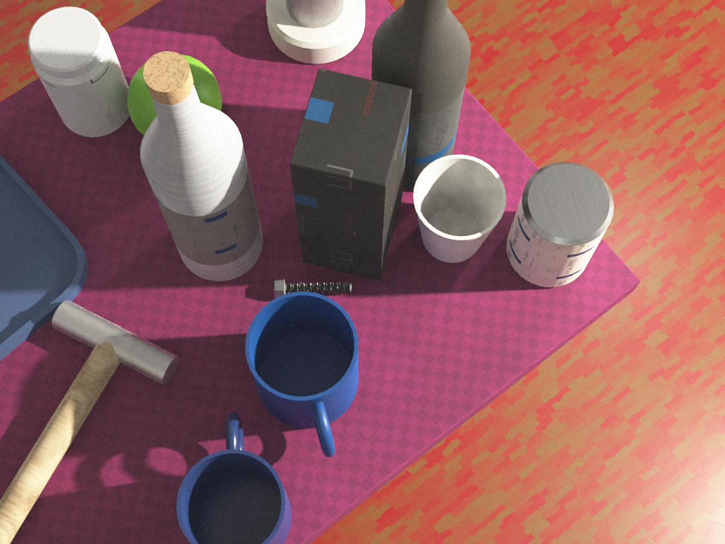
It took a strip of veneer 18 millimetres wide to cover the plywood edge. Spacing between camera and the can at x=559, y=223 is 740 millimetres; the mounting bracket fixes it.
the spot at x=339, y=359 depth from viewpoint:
799 millimetres
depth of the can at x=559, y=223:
740 millimetres
